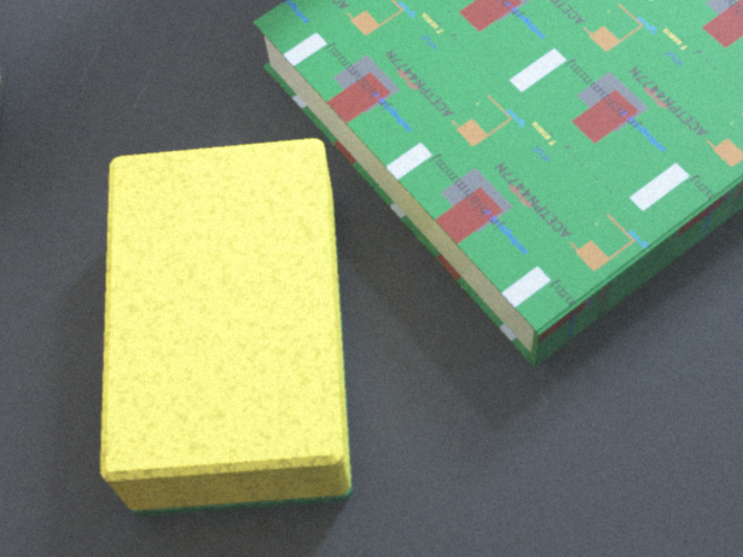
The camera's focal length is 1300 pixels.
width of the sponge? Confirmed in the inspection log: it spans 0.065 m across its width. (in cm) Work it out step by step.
True size = 6.5 cm (given)
There's nothing to calculate: the width is 6.5 cm.
